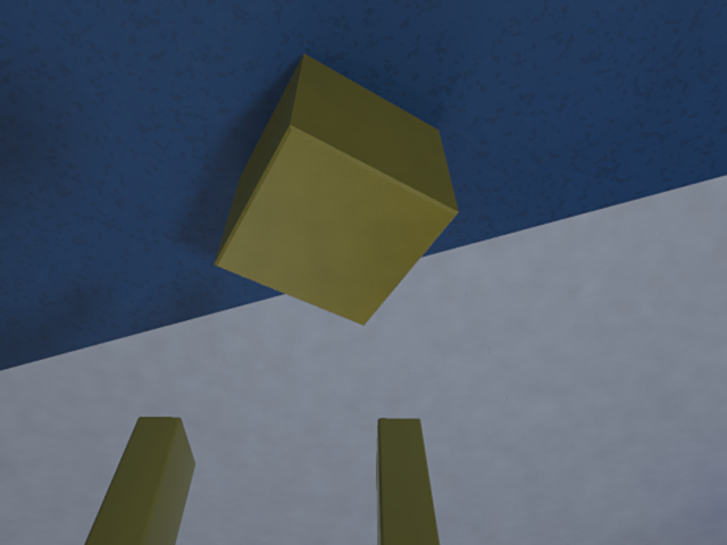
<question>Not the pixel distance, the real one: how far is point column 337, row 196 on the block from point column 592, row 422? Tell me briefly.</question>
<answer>My estimate is 1.86 metres.</answer>
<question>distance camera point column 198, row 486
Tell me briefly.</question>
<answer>Close to 2.041 metres.</answer>
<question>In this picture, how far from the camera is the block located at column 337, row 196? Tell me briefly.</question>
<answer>It's 0.184 metres away.</answer>
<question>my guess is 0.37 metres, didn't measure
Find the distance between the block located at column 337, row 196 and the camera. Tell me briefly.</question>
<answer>0.184 metres.</answer>
